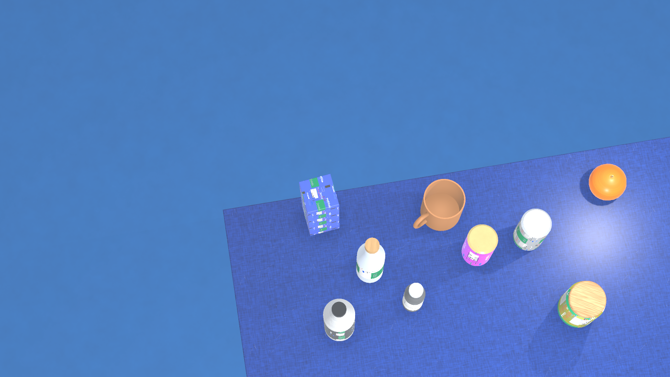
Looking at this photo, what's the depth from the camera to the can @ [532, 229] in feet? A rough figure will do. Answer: 7 feet
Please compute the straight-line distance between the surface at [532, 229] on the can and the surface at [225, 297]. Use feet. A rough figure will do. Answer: 4 feet
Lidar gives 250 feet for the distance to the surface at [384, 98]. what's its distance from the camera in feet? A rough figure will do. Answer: 250 feet can't be right. It looks like about 11 feet.
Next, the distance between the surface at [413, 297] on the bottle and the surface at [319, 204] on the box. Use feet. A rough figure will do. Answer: 1 foot
